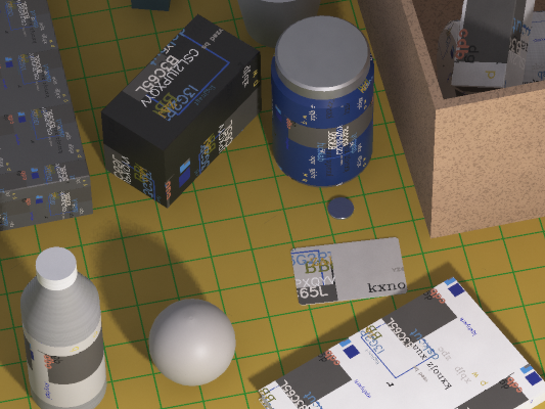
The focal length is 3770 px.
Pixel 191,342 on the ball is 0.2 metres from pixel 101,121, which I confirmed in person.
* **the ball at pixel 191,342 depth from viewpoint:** 2.6 metres
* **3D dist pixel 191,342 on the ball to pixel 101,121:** 0.2 metres
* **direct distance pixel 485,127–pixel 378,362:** 0.2 metres
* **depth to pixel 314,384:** 2.6 metres
